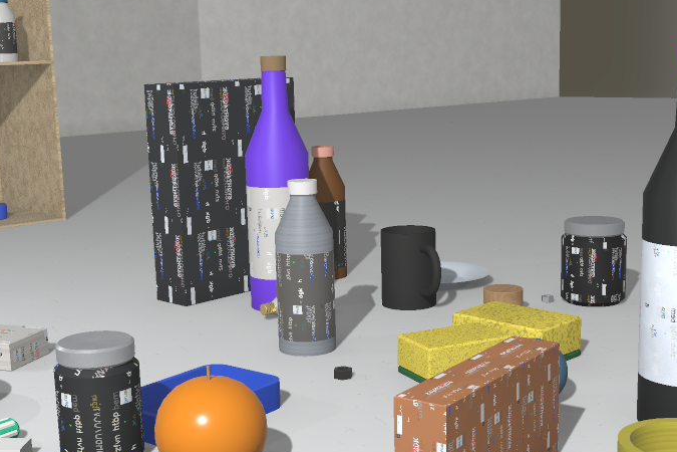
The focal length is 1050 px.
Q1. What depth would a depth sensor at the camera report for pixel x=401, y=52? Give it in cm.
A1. 548

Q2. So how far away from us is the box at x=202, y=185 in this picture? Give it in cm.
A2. 129.7

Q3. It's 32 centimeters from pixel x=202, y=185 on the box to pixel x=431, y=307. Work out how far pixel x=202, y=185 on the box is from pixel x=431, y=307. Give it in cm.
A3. 32

